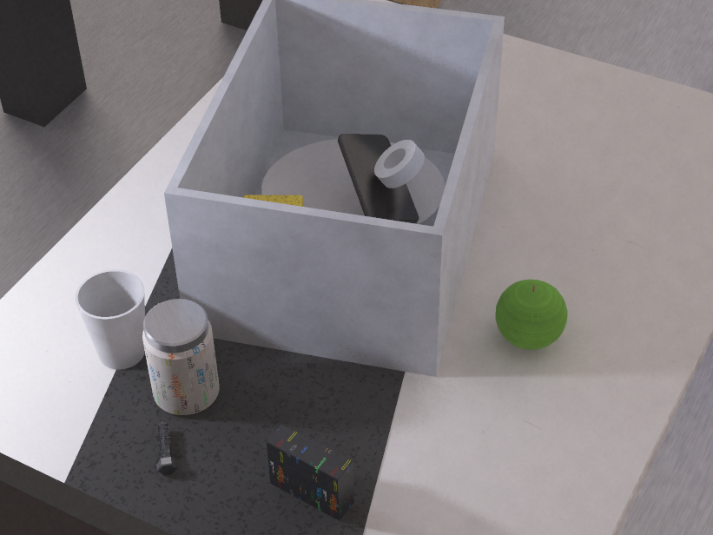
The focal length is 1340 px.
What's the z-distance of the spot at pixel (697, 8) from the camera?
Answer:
11.4 feet.
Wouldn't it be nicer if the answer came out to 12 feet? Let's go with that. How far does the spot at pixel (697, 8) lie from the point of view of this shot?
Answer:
11.4 feet.
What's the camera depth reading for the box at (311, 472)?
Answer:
4.5 feet.
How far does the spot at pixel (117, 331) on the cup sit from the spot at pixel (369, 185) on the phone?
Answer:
1.1 feet.
